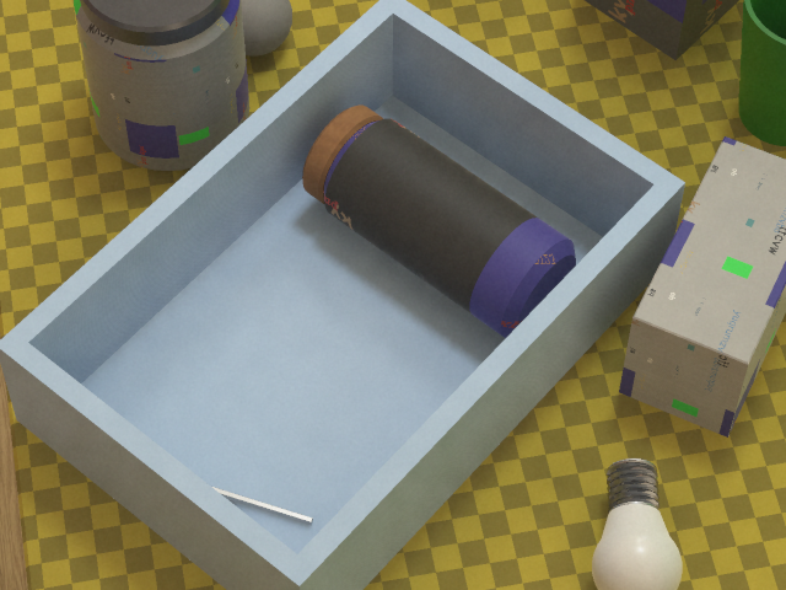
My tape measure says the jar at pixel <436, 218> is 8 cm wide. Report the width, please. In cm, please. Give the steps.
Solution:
Physical size = 8.0 cm (your figure)
Answer: 8.0 cm
